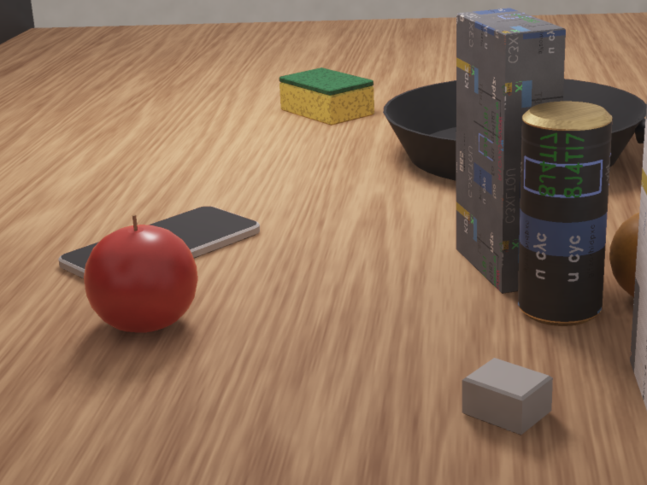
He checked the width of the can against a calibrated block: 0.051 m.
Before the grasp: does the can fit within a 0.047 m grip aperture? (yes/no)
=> No
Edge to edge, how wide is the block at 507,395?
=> 0.035 m
